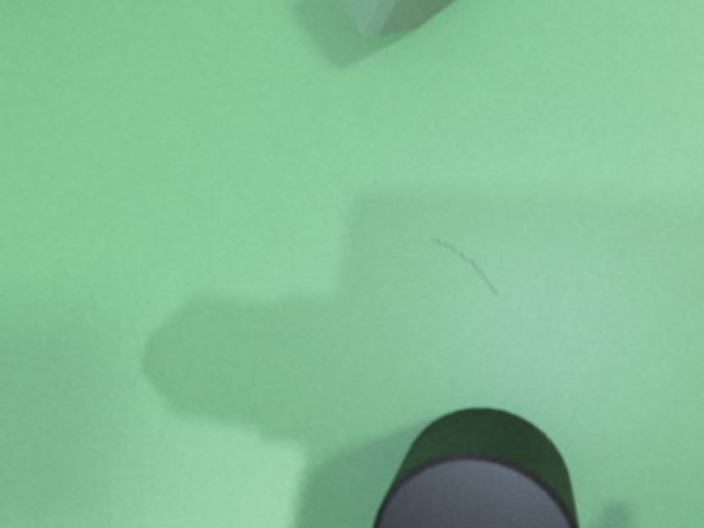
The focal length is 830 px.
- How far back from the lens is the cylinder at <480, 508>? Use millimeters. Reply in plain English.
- The cylinder at <480, 508> sits 118 mm from the camera.
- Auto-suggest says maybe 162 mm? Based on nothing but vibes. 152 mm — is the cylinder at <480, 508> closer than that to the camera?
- Yes
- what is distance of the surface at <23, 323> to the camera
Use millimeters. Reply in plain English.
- The depth at the surface at <23, 323> is 167 mm.
